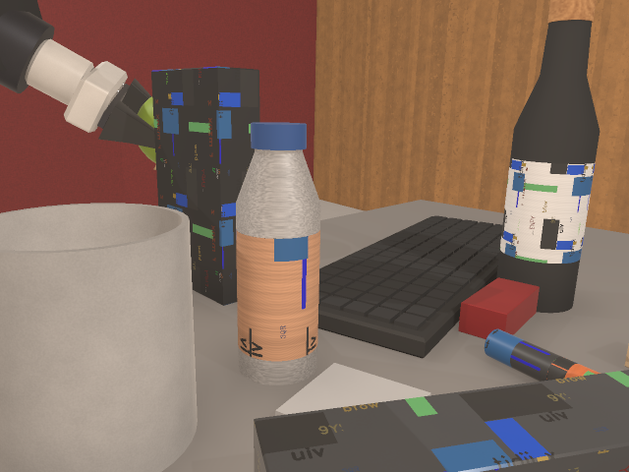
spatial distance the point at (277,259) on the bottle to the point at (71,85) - 336 millimetres
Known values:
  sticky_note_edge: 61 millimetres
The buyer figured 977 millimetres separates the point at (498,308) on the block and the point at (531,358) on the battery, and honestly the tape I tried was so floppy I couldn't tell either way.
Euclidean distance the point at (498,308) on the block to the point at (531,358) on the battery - 57 millimetres
